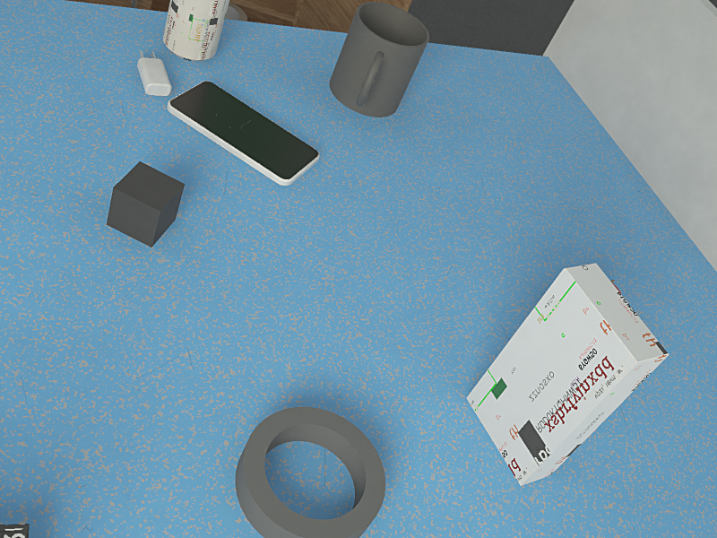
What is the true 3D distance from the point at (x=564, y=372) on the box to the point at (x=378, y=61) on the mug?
432 millimeters
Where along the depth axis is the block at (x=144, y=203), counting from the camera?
684 millimeters
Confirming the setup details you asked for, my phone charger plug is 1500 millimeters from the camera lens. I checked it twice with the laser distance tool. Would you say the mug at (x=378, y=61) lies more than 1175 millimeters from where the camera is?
No
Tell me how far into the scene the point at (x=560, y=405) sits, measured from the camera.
624 millimeters
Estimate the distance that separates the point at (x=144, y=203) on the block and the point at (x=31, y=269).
103 millimeters
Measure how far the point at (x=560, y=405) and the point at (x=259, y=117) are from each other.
450 millimeters
